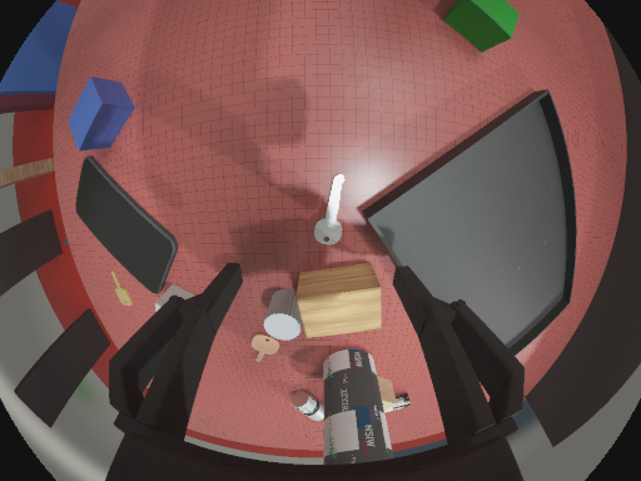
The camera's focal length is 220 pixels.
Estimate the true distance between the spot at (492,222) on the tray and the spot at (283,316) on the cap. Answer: 18.8 cm.
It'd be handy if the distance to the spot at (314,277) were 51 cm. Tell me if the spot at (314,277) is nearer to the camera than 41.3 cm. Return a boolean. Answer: True
